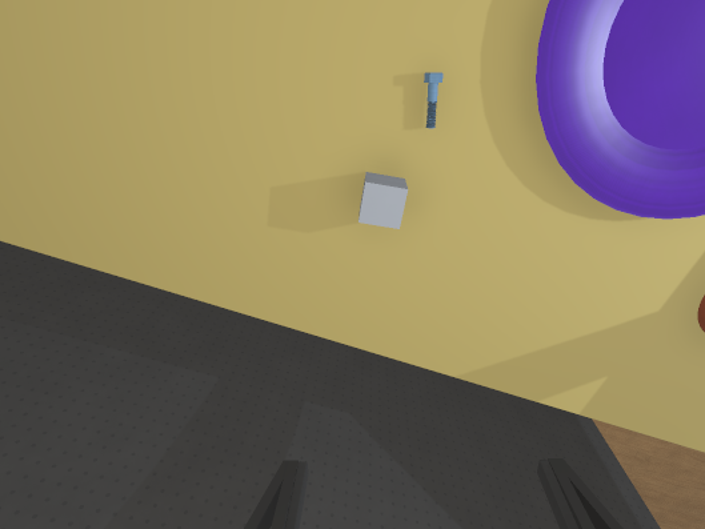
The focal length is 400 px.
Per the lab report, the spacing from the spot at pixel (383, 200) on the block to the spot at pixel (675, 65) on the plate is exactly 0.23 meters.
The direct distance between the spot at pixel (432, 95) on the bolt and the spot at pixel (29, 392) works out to 0.57 meters.
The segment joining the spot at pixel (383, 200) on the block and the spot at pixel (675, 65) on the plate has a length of 0.23 meters.
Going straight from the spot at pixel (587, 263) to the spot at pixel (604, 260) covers 0.015 meters.
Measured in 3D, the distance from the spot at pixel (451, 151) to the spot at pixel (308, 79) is 0.12 meters.
